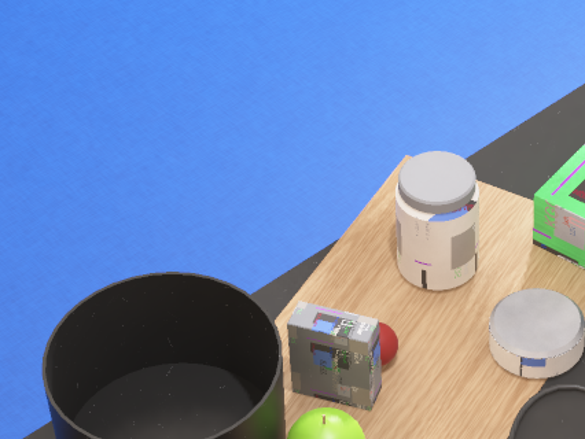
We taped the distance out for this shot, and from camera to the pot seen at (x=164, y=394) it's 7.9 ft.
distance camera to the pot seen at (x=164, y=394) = 7.9 ft
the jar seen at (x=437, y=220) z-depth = 7.9 ft
